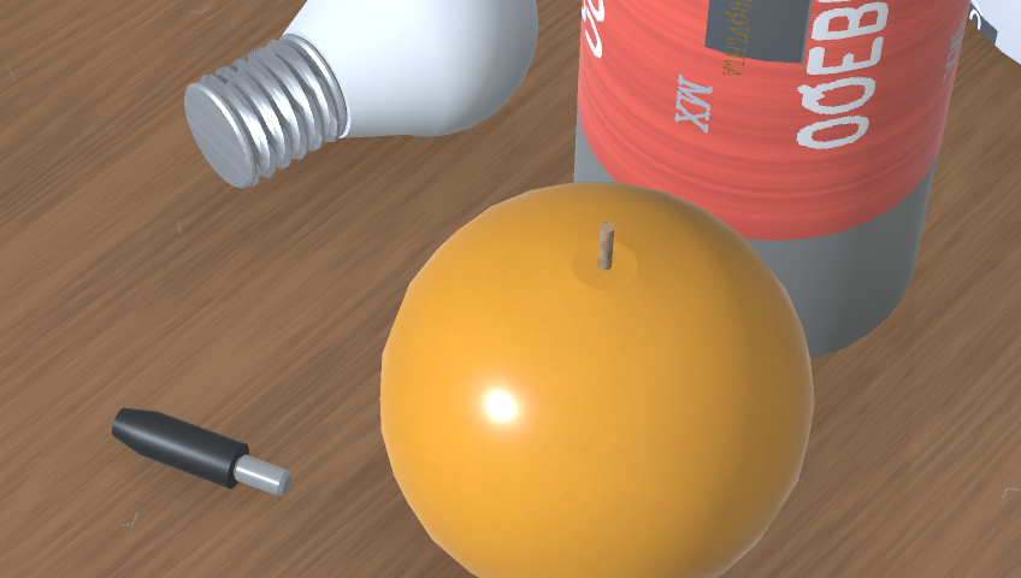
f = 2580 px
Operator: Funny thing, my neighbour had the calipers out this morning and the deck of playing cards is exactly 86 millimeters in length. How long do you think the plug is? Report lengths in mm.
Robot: 39 millimeters
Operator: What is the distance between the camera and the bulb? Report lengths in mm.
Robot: 547 millimeters
